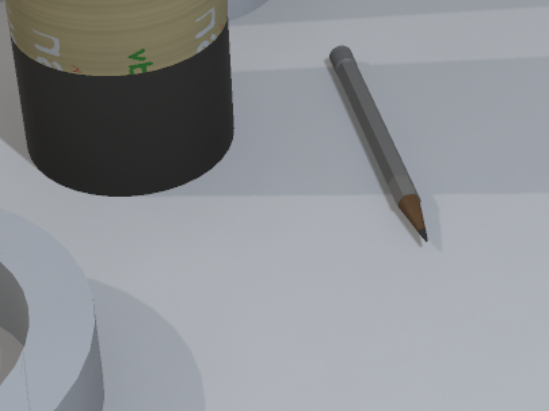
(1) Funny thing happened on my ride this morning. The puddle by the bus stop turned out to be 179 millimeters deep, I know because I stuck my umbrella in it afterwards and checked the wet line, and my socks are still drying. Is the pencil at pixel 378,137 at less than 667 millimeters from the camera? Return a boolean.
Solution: true
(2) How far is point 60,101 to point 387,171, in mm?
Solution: Somewhere around 91 millimeters.
